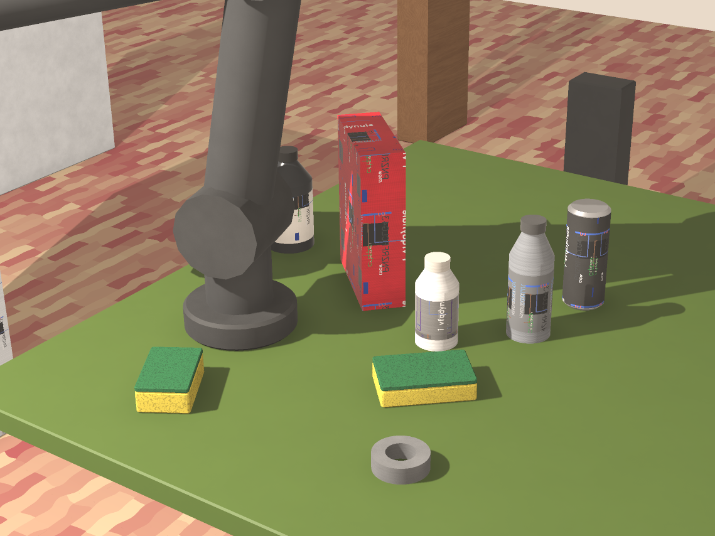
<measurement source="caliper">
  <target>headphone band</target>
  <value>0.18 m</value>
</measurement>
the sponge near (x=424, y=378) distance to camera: 1.44 m
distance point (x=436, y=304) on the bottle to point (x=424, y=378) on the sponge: 0.12 m
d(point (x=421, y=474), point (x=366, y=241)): 0.39 m
